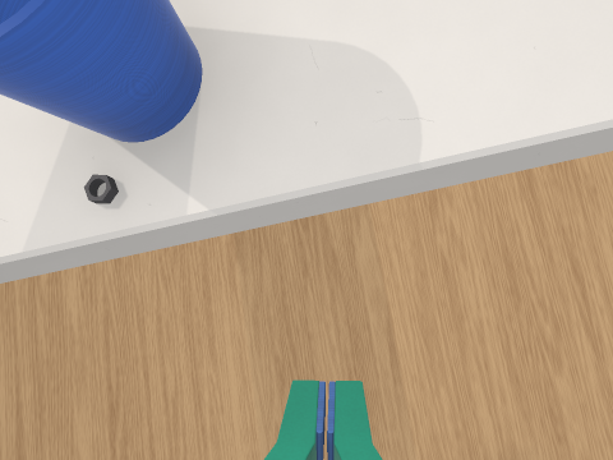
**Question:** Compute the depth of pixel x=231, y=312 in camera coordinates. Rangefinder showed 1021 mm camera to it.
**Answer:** 1021 mm

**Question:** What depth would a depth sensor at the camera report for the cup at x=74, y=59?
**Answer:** Around 154 mm

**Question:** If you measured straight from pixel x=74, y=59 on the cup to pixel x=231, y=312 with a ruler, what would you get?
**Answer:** Around 890 mm

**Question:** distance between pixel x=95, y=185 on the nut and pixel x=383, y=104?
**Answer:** Around 109 mm

